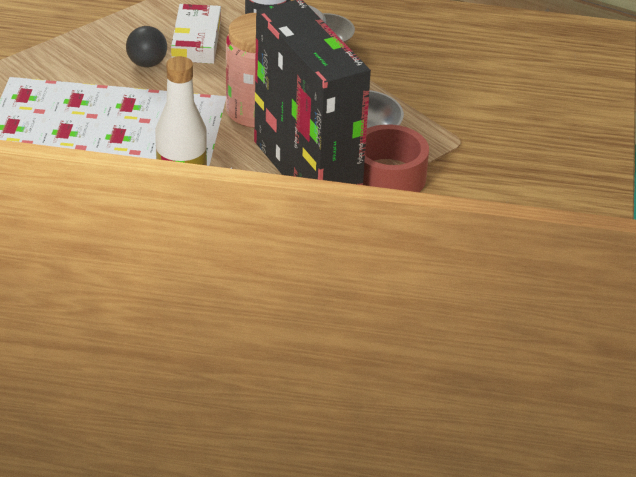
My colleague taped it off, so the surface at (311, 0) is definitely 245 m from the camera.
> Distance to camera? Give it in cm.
245 m can't be right. It looks like about 245cm.
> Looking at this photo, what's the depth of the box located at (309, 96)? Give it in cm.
Roughly 198cm.
